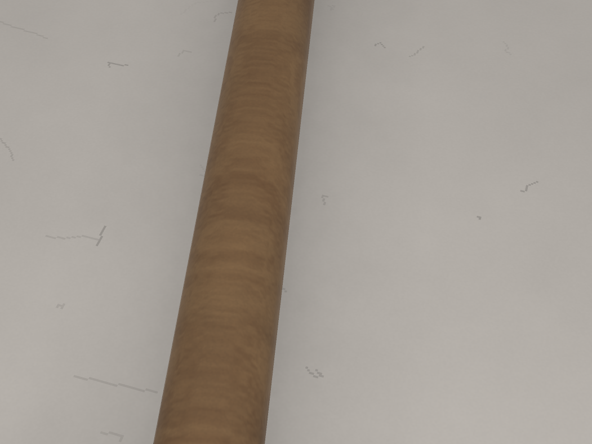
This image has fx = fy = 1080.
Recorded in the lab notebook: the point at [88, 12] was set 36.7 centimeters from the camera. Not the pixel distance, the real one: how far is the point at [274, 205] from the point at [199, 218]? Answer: 2 centimeters
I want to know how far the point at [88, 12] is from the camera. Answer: According to the information above, 36.7 centimeters.
